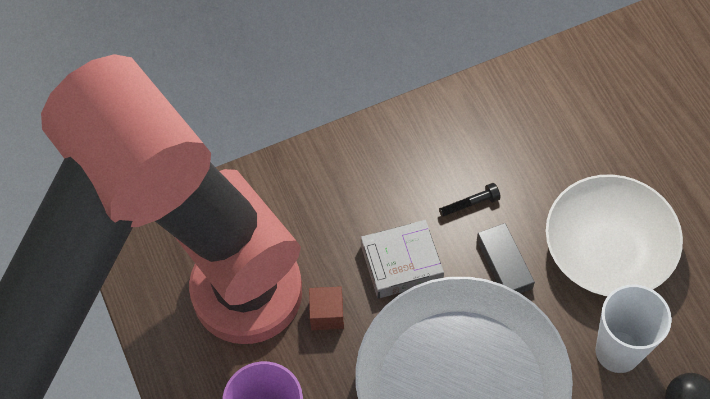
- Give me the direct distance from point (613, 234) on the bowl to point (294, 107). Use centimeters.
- approximately 127.7 cm
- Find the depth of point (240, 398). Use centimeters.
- approximately 131.9 cm
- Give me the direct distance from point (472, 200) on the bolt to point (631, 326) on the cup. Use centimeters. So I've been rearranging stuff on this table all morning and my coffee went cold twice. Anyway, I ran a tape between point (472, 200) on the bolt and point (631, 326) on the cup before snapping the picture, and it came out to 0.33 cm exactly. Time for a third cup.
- It looks closer to 24.2 cm, so I'd double-check that 0.33 cm.
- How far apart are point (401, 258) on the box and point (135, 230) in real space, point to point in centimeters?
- approximately 32.9 cm
